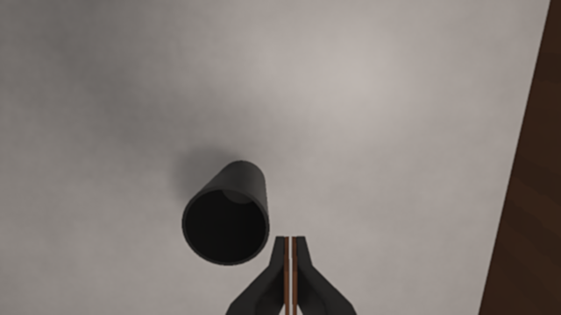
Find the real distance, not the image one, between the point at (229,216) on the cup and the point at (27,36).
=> About 259 millimetres.
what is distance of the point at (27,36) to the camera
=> About 363 millimetres.
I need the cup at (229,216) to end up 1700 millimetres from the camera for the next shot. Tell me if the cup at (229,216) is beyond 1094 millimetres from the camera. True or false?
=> False.
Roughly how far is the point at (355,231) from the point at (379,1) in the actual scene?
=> About 231 millimetres.
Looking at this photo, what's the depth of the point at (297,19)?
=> About 350 millimetres.
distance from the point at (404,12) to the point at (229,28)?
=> About 161 millimetres.
